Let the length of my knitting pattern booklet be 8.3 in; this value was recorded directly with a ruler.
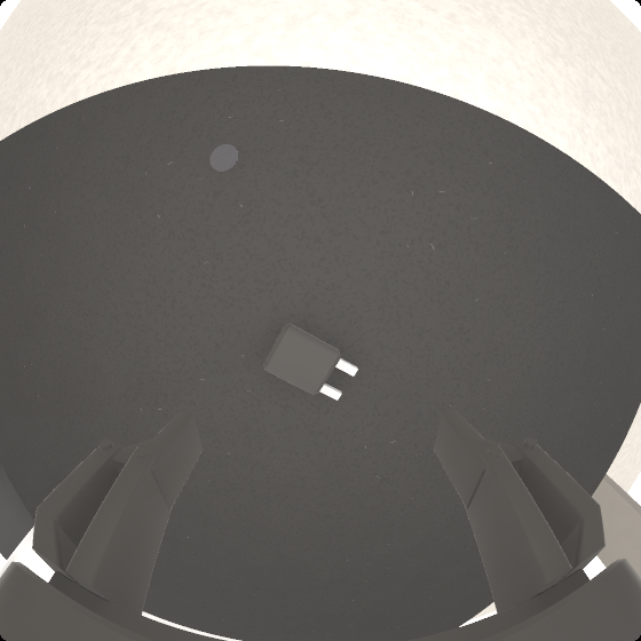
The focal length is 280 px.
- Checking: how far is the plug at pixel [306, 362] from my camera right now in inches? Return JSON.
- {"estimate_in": 7.3}
